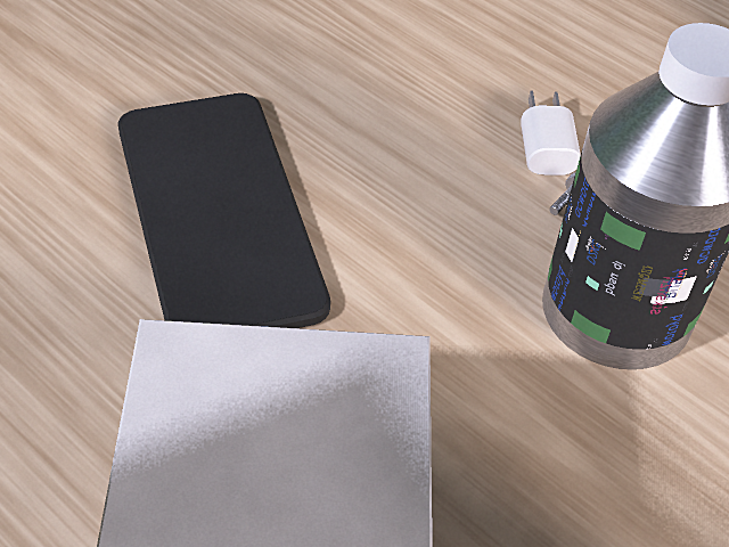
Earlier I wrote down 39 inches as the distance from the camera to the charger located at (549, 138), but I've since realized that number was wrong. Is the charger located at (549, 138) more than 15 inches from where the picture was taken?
yes
